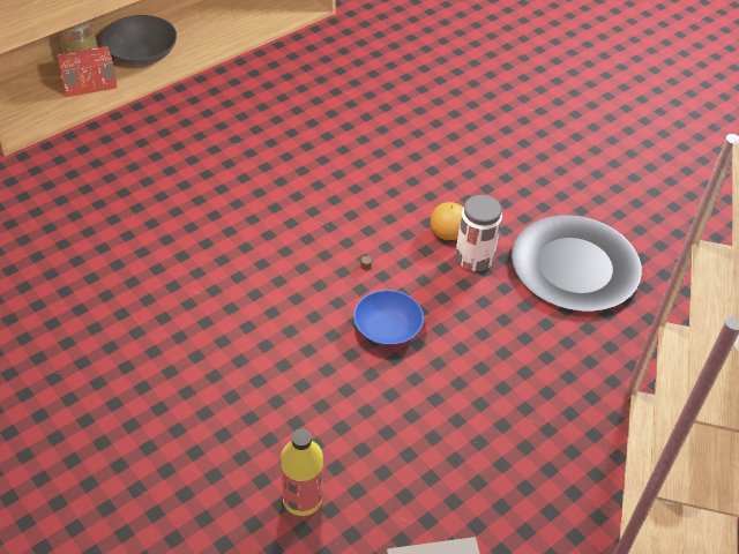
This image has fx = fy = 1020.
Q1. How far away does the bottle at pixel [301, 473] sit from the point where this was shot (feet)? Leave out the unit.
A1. 5.1

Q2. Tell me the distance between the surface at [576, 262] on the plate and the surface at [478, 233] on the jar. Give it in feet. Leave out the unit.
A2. 0.8

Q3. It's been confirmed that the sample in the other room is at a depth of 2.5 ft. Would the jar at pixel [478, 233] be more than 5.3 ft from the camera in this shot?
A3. Yes.

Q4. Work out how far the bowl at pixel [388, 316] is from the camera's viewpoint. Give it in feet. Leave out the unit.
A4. 6.3

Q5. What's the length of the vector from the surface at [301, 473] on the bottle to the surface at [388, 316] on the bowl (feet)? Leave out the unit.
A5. 1.5

